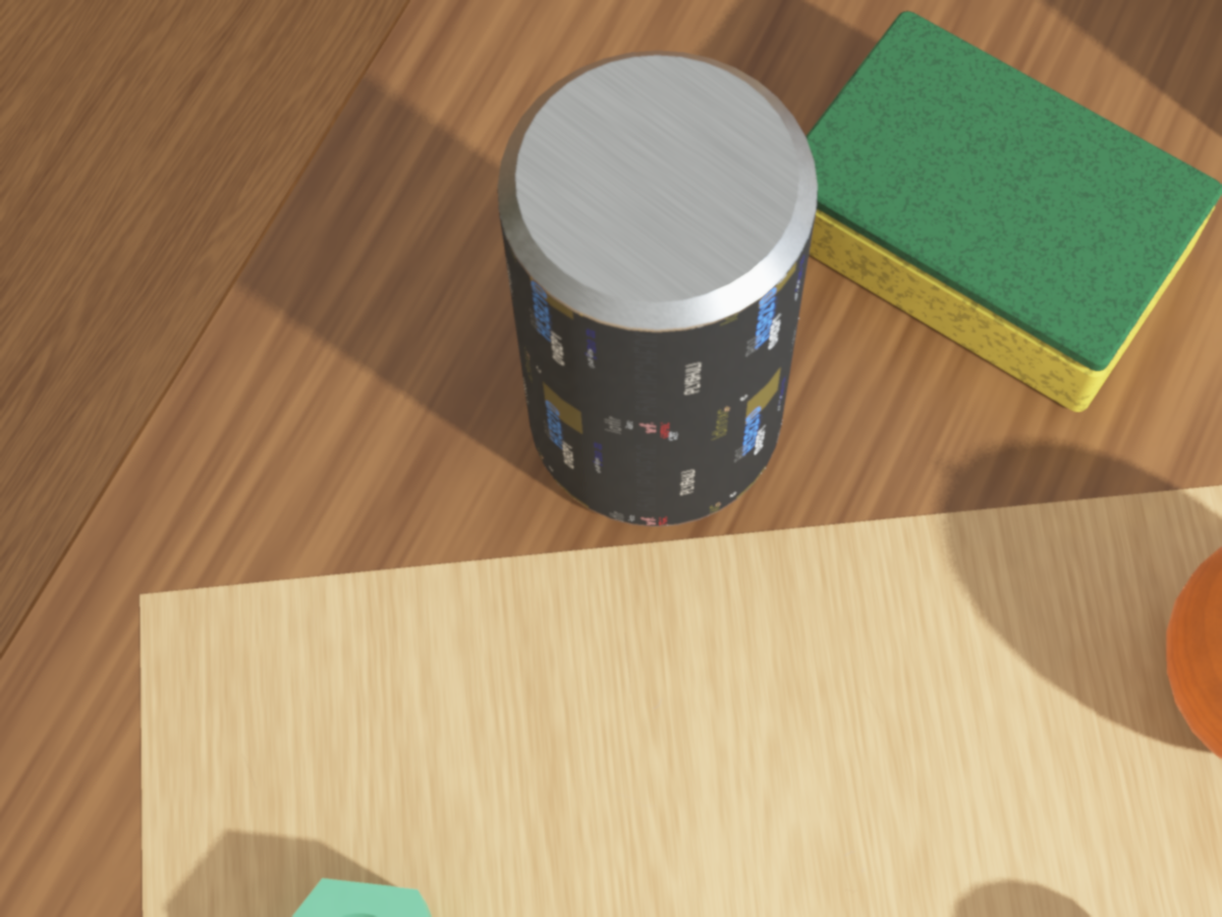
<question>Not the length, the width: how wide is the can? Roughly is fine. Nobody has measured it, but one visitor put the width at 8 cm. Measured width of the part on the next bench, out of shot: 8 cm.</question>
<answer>7 cm</answer>
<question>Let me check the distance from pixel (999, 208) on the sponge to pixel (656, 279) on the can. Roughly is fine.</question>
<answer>14 cm</answer>
